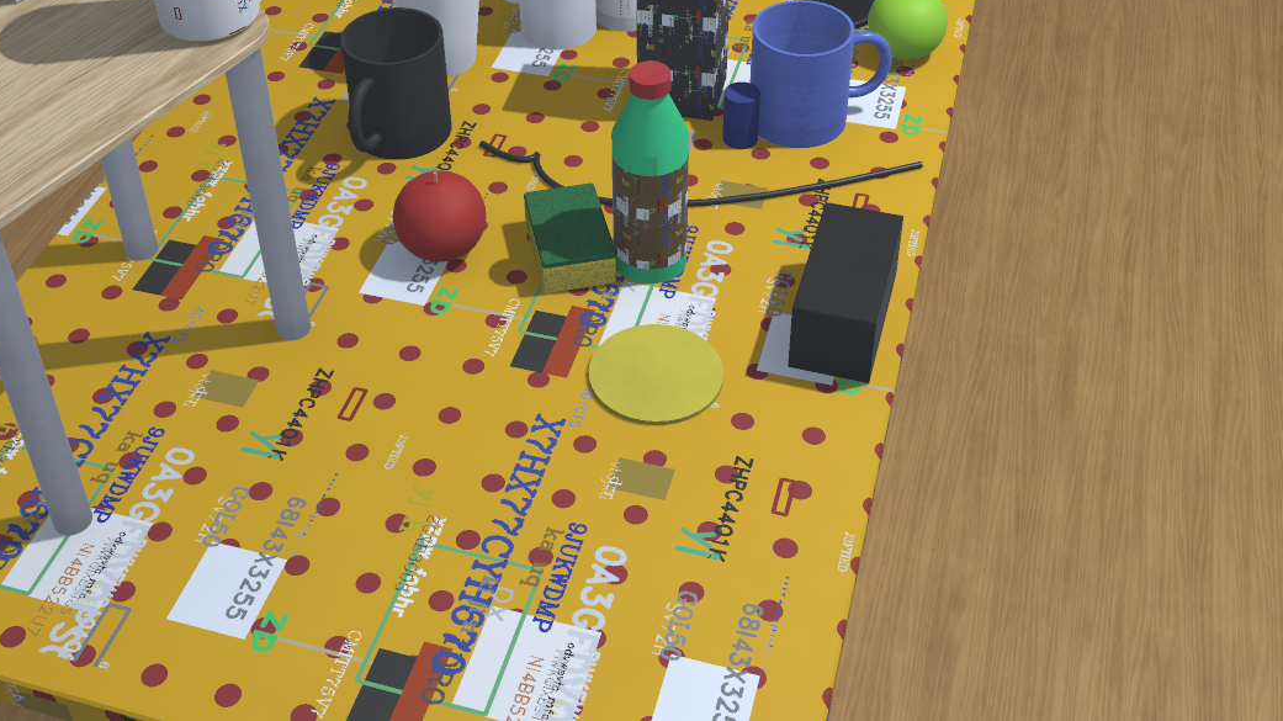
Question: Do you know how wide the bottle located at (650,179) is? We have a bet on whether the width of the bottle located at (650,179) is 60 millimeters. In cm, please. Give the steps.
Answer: Depth: about 120.0 cm
Edges: (613, 172), (688, 172)
Apparent size = 688 - 613 = 75 px
Focal length: about 1620 px
Real size = depth * apparent size / focal length = 120.0 * 75 / 1620 = 5.6 cm
